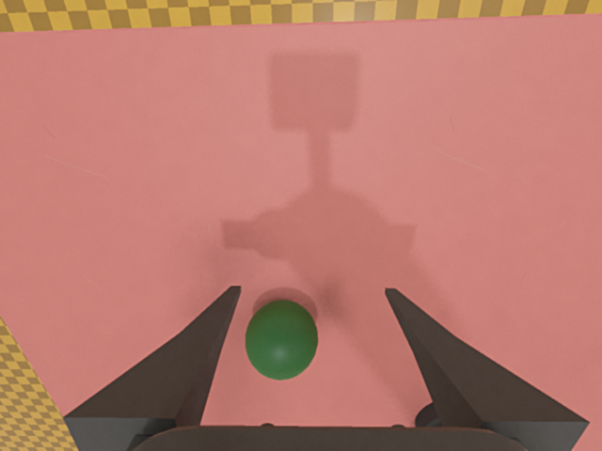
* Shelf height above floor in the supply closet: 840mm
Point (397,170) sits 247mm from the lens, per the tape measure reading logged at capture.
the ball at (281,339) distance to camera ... 241mm
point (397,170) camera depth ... 247mm
